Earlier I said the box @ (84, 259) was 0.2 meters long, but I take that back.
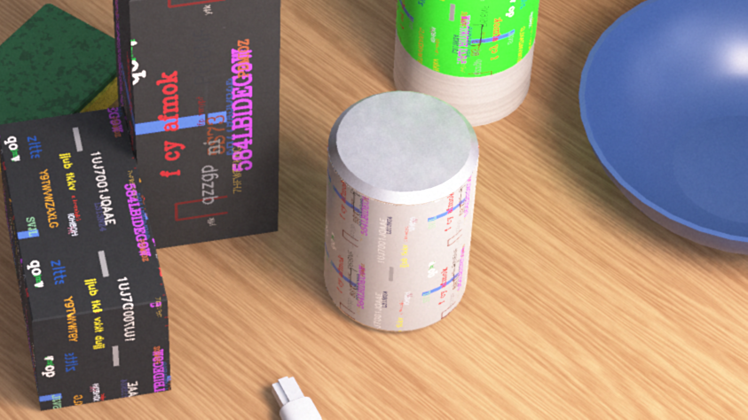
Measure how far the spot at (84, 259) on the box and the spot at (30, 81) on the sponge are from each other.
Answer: about 0.18 meters
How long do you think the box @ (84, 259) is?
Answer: about 0.15 meters
